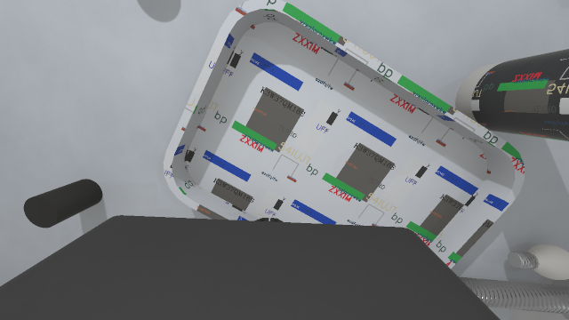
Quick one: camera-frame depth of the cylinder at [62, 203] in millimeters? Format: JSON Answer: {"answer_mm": 158}
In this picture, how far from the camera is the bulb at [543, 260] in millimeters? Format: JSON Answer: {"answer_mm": 165}
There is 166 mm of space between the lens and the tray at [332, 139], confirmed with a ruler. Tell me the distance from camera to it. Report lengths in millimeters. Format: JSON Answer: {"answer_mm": 166}
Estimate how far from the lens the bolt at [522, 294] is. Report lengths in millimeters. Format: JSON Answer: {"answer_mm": 169}
